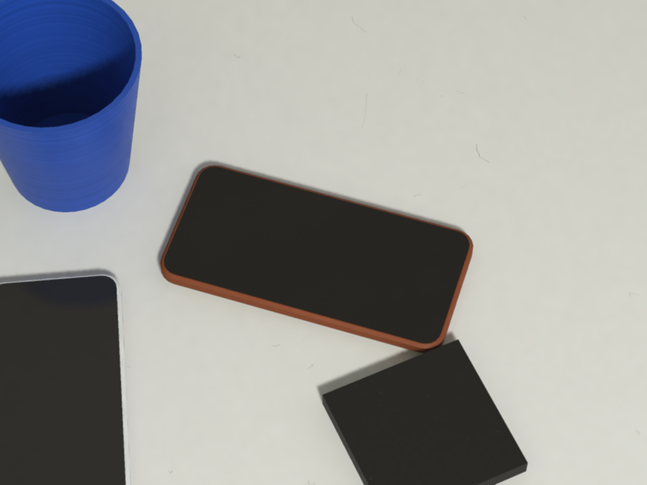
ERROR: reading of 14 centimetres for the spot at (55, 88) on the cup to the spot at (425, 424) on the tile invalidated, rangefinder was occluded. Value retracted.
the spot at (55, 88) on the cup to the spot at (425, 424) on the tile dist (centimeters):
27
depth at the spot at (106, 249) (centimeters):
100.5
